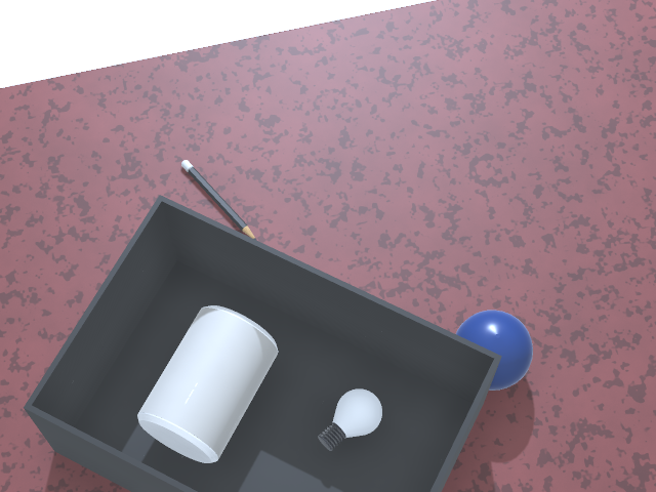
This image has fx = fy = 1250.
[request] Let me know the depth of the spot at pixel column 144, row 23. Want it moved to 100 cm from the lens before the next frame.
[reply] The spot at pixel column 144, row 23 sits about 227.6 cm away.
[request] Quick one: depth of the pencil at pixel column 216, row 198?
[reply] Looks like 112.6 cm.
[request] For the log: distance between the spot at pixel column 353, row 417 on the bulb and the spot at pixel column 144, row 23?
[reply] ~142.5 cm
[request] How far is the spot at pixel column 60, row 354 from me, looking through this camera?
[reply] The depth is 94.3 cm.
